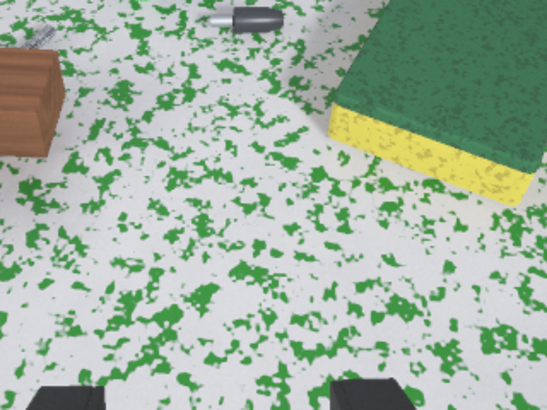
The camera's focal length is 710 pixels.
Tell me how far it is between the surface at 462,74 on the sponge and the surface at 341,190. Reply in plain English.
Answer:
Around 6.3 centimetres, point to point.
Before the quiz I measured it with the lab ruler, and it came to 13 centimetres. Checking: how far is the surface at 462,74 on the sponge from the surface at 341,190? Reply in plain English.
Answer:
It comes to 13 centimetres.
